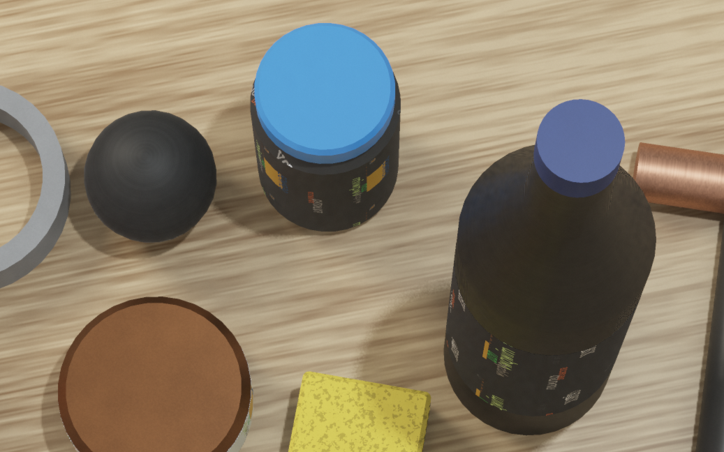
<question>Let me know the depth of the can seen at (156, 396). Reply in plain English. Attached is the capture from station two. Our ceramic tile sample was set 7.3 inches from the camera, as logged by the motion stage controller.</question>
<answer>Looks like 44.2 inches.</answer>
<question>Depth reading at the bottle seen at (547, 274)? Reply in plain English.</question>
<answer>Around 37.4 inches.</answer>
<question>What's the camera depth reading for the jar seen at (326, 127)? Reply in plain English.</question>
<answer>42.4 inches.</answer>
